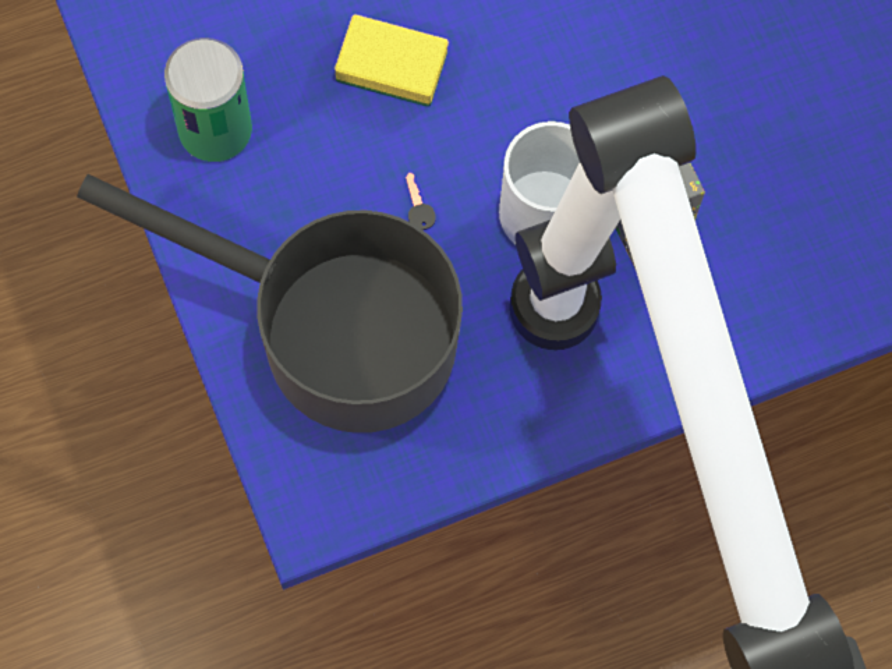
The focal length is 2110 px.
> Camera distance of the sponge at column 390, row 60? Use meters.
Approximately 1.89 m
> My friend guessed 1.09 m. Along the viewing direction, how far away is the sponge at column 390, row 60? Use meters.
Approximately 1.89 m
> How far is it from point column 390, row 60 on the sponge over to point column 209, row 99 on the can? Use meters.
Approximately 0.2 m
